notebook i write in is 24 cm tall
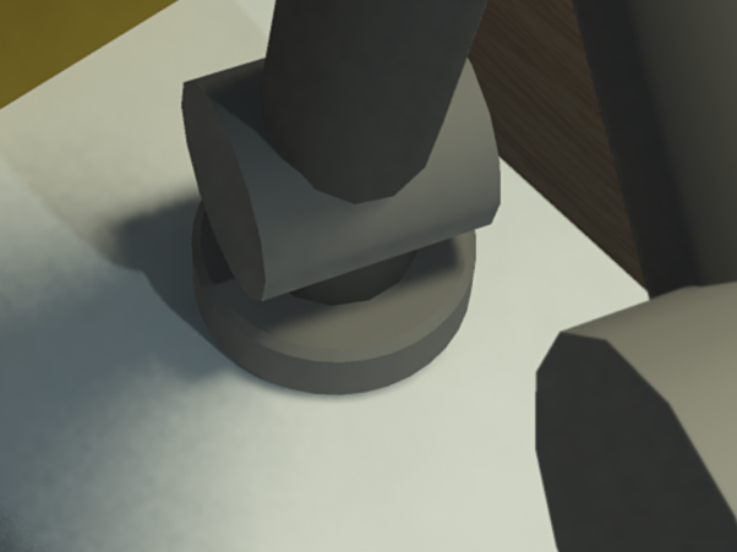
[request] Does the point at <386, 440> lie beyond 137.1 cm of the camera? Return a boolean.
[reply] false
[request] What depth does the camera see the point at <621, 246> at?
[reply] 112.4 cm
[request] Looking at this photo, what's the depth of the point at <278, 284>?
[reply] 84.2 cm
